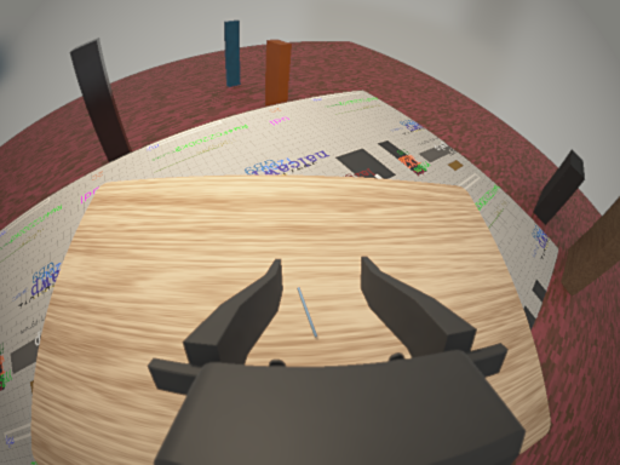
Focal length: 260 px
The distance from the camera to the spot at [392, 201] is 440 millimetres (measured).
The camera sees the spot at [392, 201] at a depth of 440 millimetres.
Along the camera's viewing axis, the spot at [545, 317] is 1455 millimetres out.
